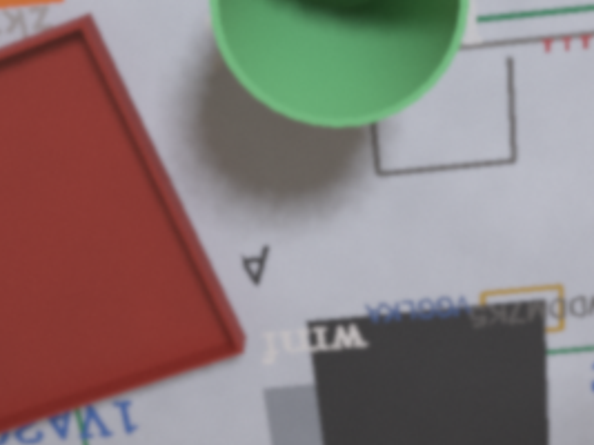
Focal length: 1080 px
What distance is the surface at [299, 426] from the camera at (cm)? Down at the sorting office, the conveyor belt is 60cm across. 57.4
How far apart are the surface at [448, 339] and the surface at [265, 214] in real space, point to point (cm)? 11.5
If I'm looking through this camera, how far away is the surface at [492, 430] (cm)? 57.2
